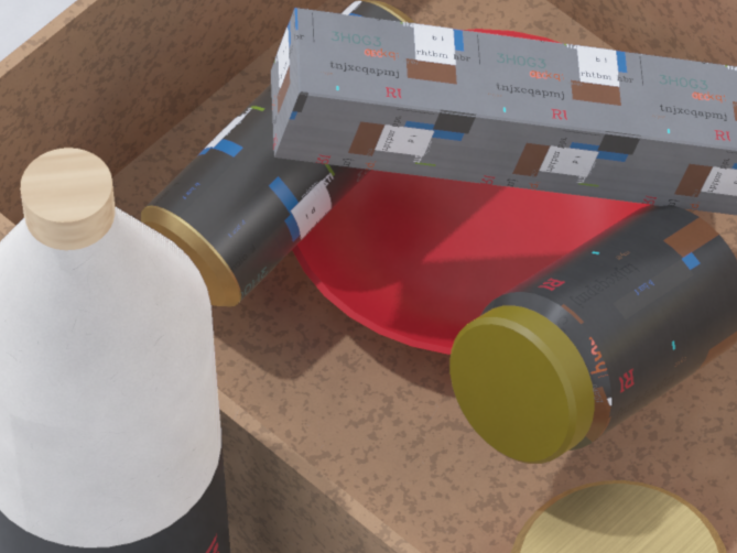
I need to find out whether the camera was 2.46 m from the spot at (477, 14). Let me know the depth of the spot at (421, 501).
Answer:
1.68 m.
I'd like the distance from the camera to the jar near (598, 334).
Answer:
1.59 m.
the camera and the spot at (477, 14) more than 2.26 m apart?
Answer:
No.
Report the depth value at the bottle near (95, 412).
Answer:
1.43 m.
